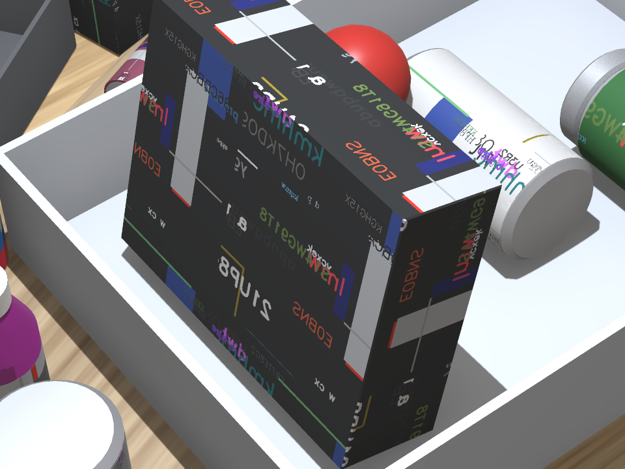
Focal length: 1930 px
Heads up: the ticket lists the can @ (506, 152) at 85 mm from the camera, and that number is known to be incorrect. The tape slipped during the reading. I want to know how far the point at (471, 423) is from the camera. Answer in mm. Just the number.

895

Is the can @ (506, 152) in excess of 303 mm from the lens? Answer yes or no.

yes

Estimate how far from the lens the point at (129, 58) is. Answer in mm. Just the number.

1147

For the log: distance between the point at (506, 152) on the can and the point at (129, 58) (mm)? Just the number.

251

